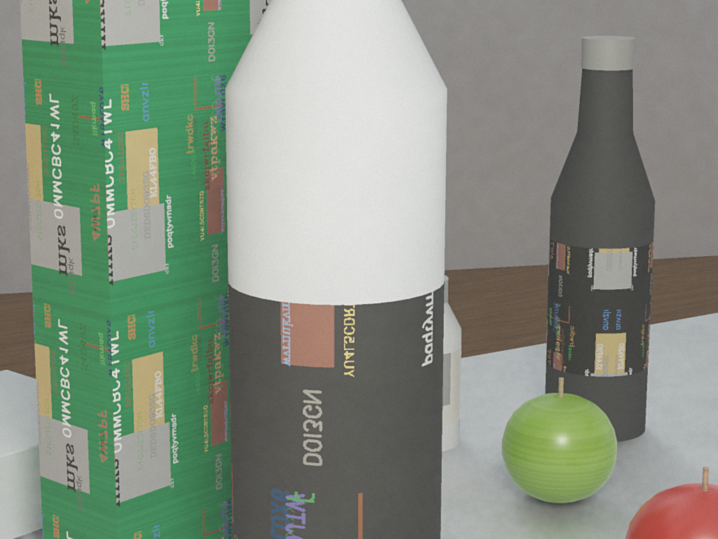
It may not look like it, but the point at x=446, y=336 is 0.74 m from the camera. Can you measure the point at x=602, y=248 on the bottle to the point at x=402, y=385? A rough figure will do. 0.25 m
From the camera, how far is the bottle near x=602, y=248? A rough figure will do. 0.74 m
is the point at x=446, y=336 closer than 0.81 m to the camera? yes
